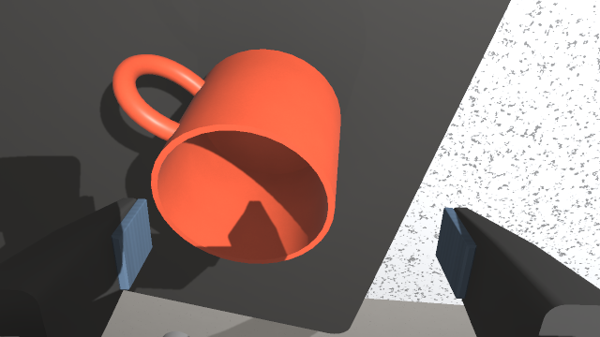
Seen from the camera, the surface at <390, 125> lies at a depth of 26.4 centimetres.
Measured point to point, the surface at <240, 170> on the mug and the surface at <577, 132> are 19.9 centimetres apart.
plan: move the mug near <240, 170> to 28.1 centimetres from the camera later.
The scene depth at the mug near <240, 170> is 28.7 centimetres.
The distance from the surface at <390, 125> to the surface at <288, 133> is 9.6 centimetres.
